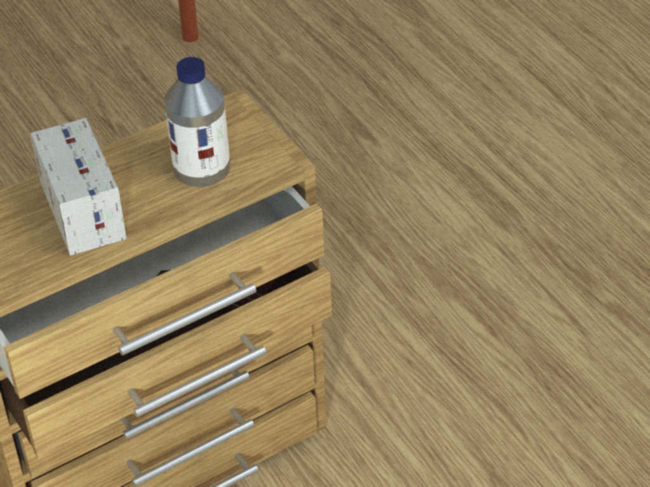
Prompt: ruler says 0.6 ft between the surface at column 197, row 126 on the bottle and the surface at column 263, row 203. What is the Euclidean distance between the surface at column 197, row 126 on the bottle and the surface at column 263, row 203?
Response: 0.6 ft

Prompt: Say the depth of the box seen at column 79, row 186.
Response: approximately 5.1 ft

